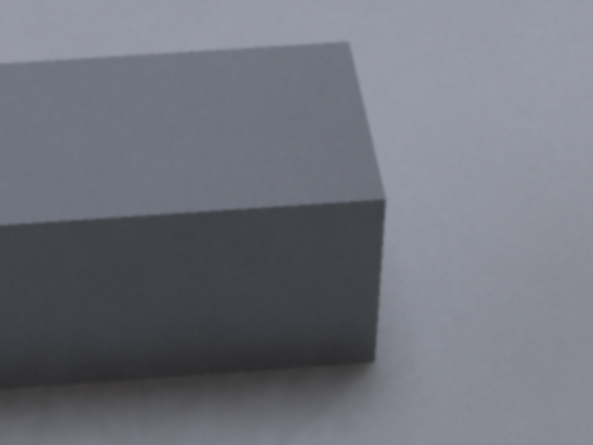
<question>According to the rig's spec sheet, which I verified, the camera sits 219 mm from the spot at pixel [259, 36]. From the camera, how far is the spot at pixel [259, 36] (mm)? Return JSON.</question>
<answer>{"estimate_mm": 219}</answer>
